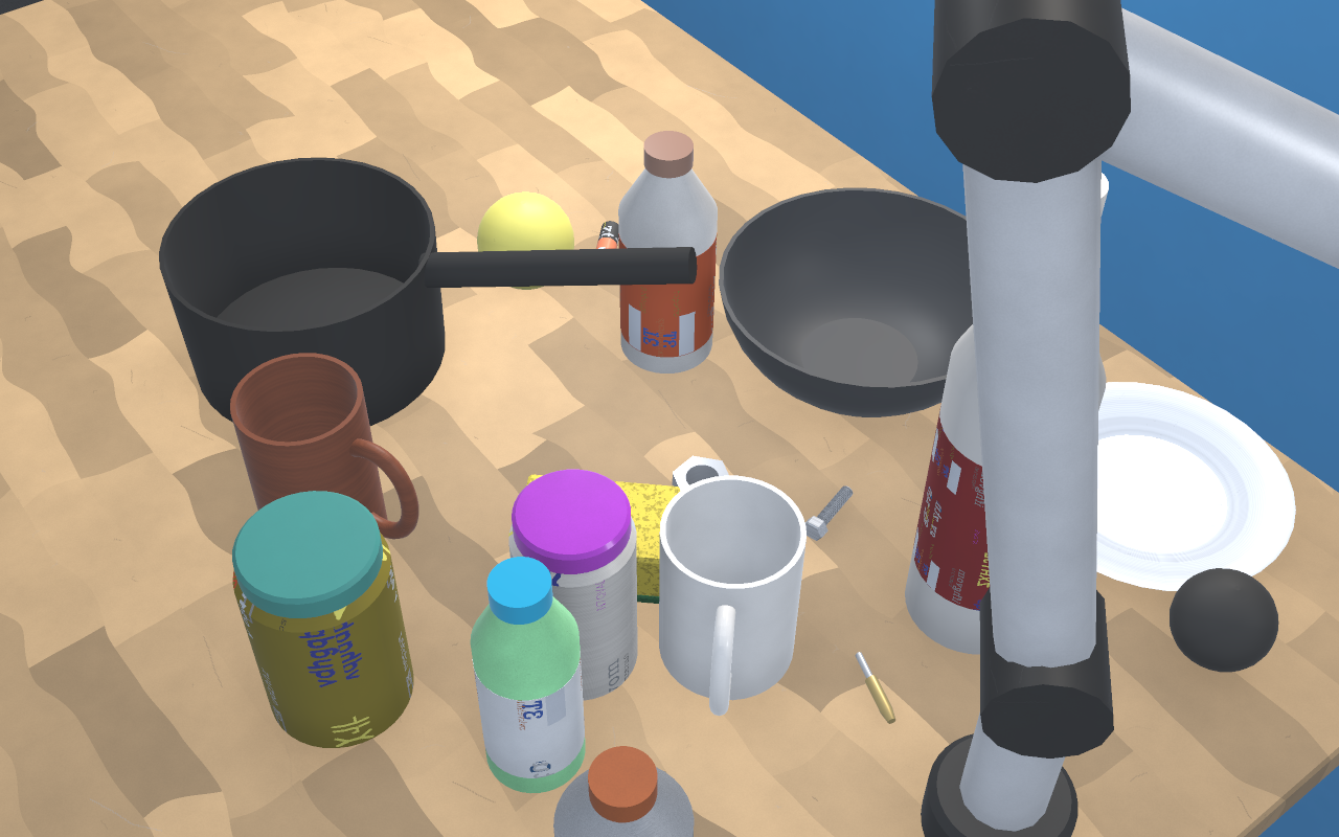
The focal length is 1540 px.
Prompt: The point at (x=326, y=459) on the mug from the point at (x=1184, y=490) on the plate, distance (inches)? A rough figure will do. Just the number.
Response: 20

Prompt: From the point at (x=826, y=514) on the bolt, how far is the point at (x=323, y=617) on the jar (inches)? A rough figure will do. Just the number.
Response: 13

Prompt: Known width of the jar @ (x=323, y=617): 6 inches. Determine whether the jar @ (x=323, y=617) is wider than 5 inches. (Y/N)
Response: Y

